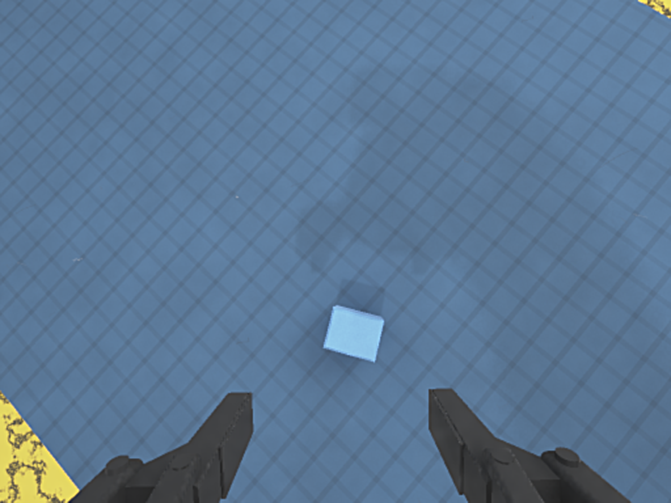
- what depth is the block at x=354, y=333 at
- 0.179 m
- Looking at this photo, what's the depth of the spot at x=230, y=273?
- 0.225 m
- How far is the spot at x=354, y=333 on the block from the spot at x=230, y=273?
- 0.107 m
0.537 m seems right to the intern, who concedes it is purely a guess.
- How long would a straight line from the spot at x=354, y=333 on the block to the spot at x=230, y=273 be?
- 0.107 m
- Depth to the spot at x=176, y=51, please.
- 0.258 m
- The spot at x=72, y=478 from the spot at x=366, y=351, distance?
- 0.233 m
